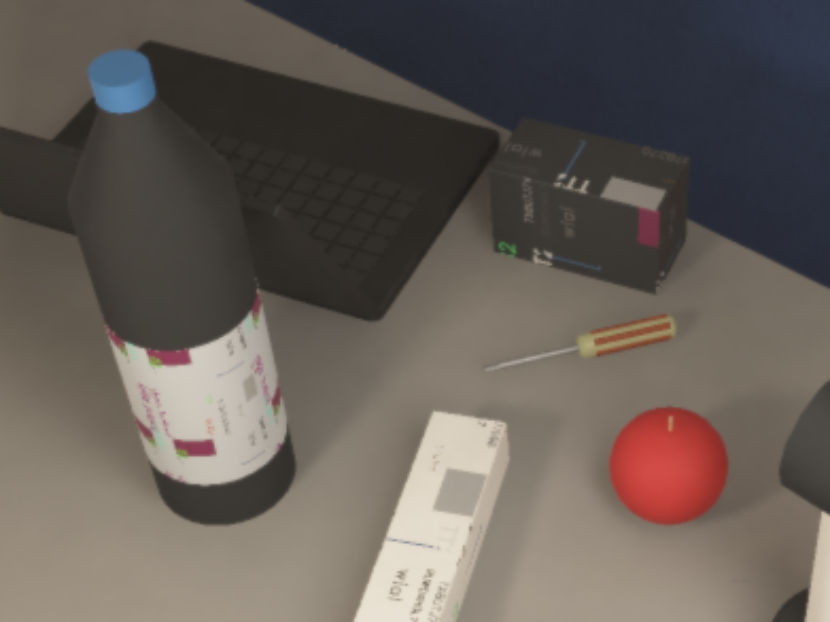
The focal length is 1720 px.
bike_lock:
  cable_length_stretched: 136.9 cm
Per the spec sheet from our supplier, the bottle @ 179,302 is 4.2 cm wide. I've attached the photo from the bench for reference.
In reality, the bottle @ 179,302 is 4.2 cm wide.
